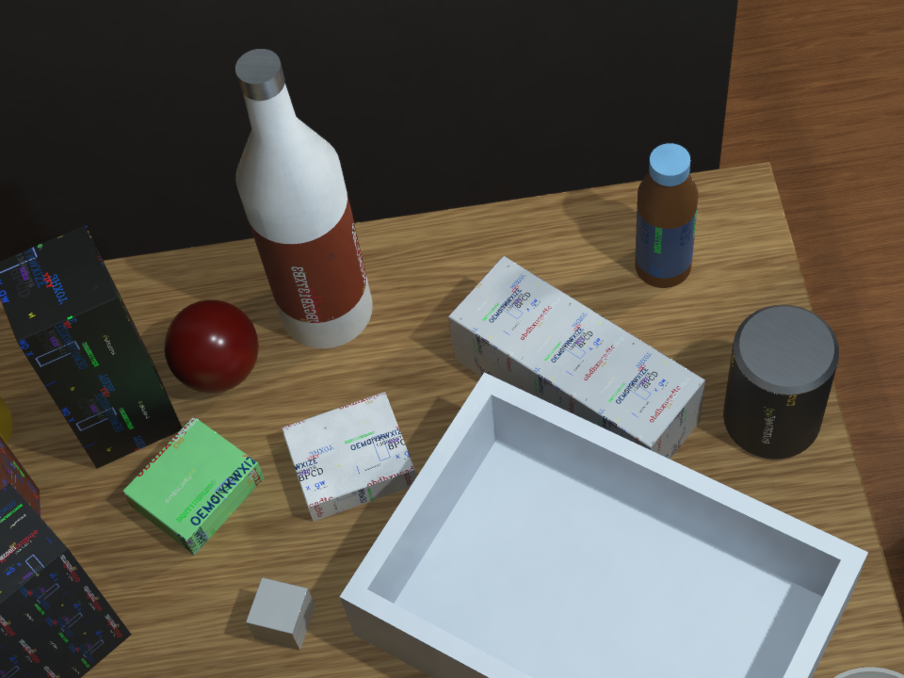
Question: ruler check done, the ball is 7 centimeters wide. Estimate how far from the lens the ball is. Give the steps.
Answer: Physical size = 7.0 cm (as stated)
Edges: (164, 346), (258, 346)
Size in pixels = 258 − 164 = 94 px
Focal length ≈ 1540 px
Depth = focal length × physical size ÷ size in pixels = 1540 × 7.0 ÷ 94 = 114.7 cm
